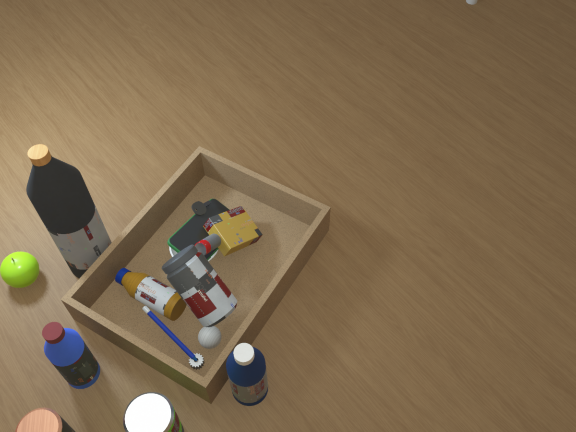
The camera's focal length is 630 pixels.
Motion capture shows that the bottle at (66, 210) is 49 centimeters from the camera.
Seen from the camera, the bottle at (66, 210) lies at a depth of 49 centimeters.
